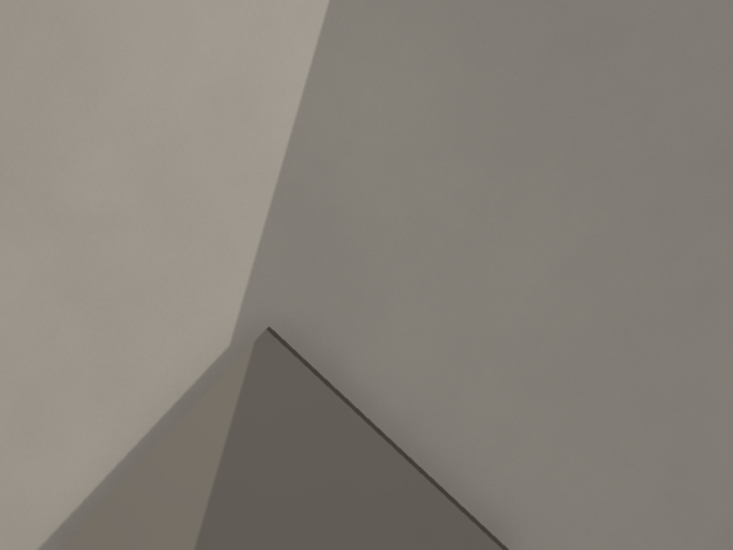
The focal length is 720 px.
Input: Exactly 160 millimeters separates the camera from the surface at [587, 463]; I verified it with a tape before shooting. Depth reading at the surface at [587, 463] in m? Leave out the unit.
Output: 0.16
